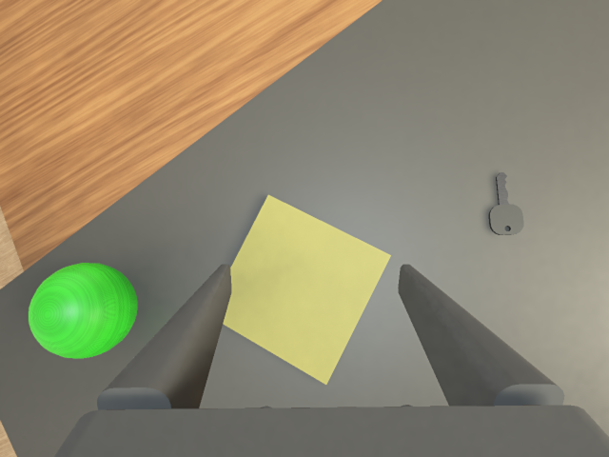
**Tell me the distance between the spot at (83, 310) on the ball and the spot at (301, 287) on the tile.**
143 millimetres

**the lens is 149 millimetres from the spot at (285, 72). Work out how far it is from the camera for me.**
149 millimetres

